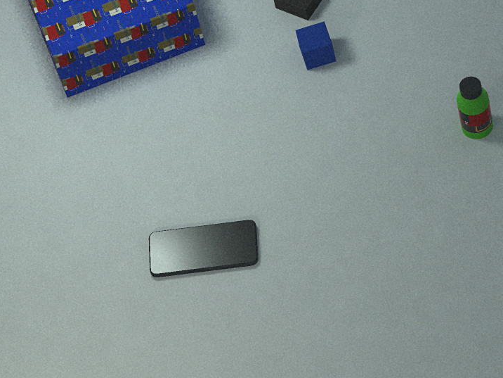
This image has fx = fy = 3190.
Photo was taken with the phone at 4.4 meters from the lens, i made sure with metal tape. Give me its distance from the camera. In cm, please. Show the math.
Distance from the camera = 440.0 cm (as stated)
Answer: 440.0 cm
